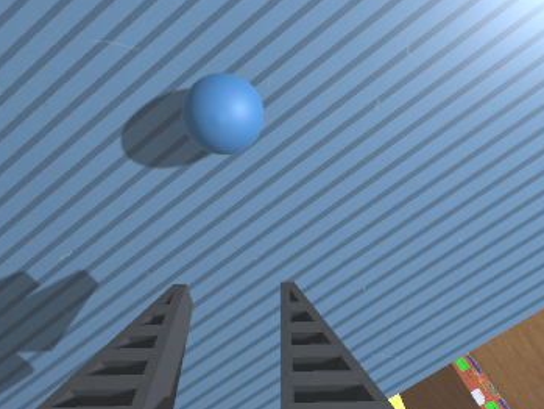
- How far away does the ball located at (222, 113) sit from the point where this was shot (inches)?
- 5.6 inches
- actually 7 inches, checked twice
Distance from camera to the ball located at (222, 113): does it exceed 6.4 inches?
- yes
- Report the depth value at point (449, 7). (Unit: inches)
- 7.9 inches
